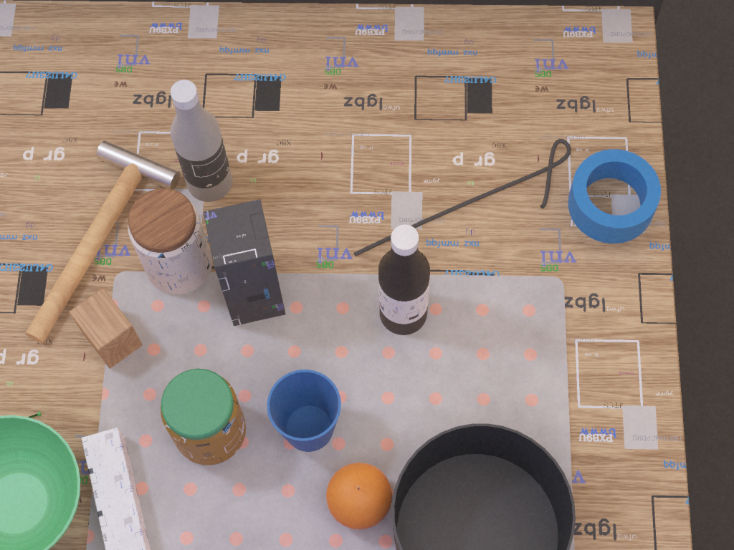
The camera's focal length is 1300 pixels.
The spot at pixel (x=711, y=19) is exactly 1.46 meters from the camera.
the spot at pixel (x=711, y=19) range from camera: 1.46 meters
